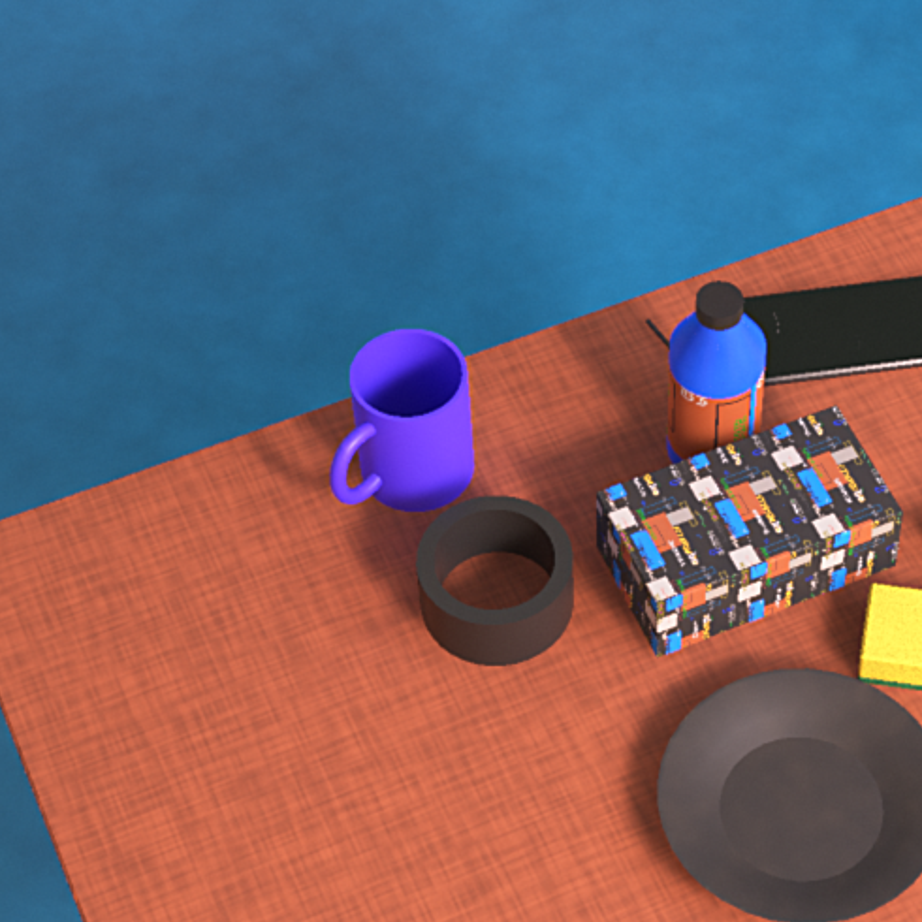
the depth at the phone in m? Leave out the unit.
1.9

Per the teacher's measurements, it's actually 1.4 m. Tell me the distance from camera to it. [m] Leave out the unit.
1.4

